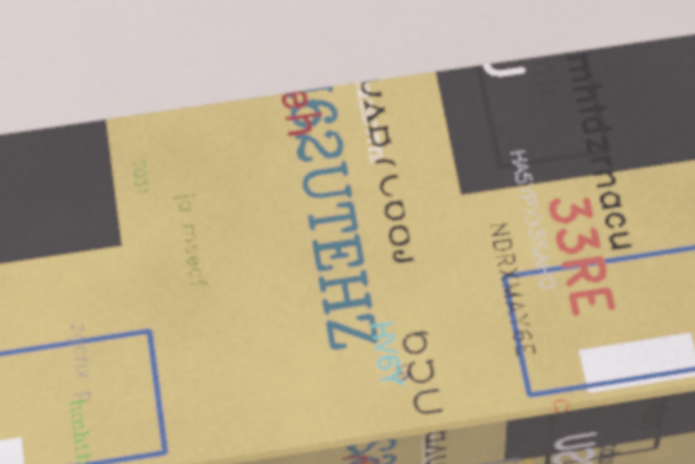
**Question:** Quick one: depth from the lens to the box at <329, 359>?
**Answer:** Somewhere near 14.6 in.

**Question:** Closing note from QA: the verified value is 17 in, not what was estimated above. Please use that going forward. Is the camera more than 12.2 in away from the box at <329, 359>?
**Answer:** yes

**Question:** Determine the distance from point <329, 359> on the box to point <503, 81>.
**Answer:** 2.8 in

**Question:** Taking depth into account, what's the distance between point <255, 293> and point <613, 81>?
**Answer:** 3.4 in

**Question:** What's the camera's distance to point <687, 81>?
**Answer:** The camera is 18.1 in from point <687, 81>.

